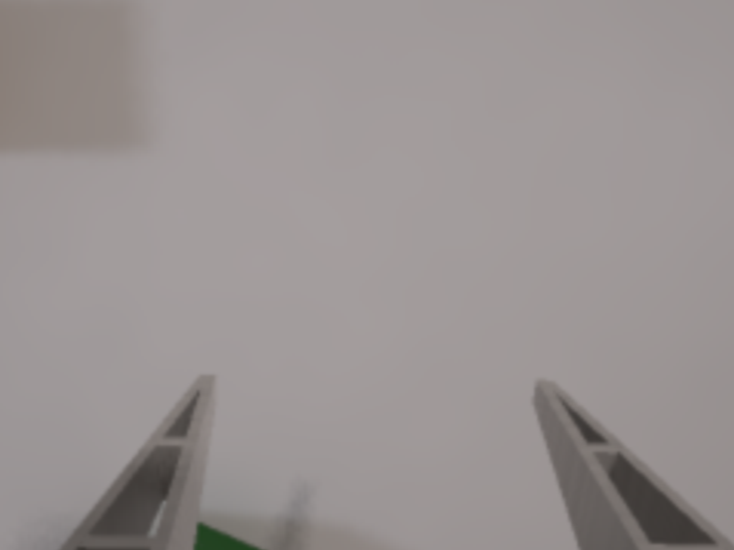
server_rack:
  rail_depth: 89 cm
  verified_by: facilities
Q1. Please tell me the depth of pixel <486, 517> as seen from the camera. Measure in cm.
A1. 28.3 cm

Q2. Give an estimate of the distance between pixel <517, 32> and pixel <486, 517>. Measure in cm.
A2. 17.3 cm

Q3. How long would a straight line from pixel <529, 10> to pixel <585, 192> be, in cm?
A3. 5.7 cm

